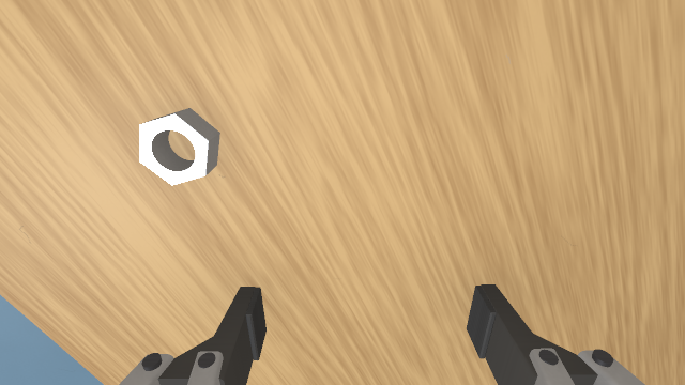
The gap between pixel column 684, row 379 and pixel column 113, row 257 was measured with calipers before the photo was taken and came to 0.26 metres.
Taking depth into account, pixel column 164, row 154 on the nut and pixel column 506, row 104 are 0.108 metres apart.
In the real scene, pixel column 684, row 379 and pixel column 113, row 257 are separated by 0.26 metres, point to point.
